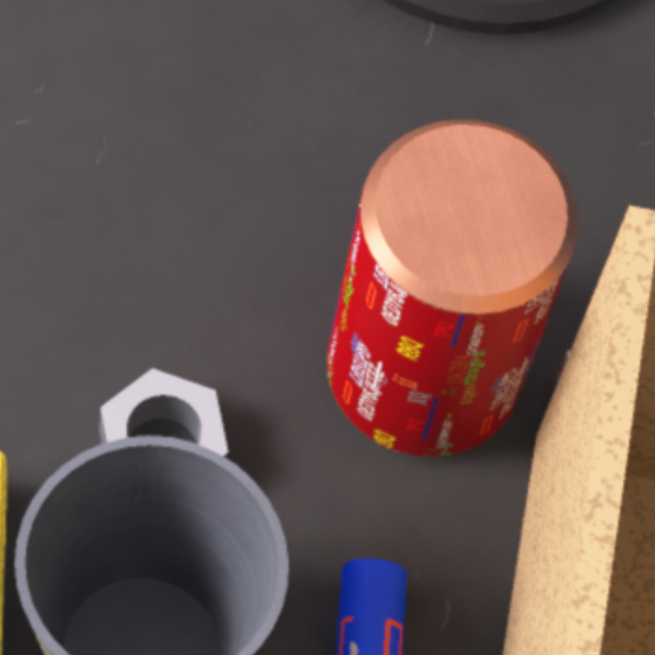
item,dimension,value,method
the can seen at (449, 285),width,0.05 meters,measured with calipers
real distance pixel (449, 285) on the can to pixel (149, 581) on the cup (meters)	0.12
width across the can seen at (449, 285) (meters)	0.05
